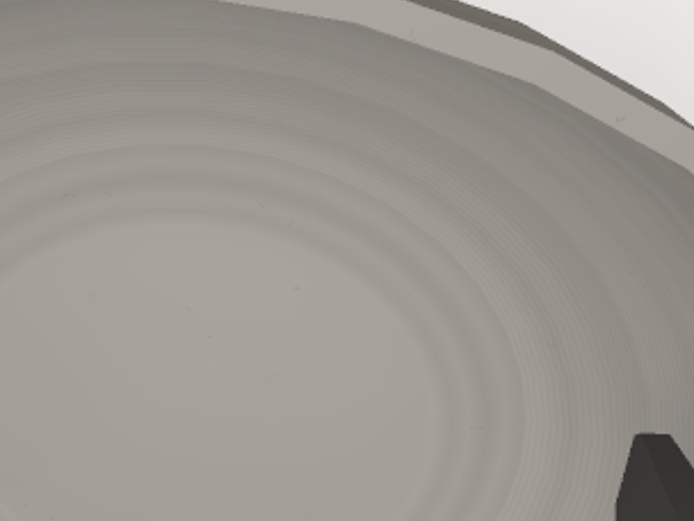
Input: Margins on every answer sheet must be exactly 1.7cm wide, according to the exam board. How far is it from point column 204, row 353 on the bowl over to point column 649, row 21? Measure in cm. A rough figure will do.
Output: 8
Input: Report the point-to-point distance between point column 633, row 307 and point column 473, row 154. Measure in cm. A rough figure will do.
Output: 3
